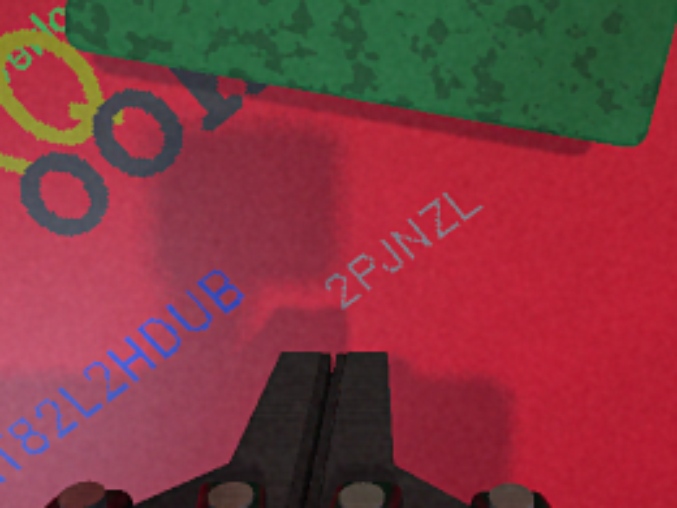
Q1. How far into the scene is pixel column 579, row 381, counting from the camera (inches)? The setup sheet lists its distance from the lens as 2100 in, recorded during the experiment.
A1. I think there's been a mix-up: it looks like 8.7 in, not 2100 in.

